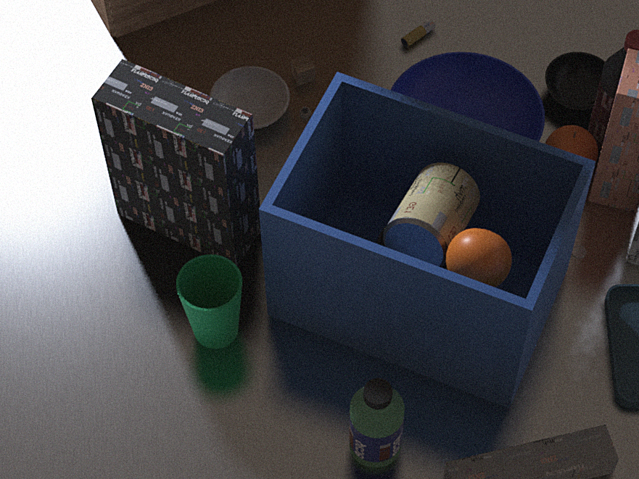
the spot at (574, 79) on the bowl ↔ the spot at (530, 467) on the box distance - 1.9 ft.
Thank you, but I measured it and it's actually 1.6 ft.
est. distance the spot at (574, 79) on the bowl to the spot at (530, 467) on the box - 1.6 ft.
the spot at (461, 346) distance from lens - 4.3 ft.
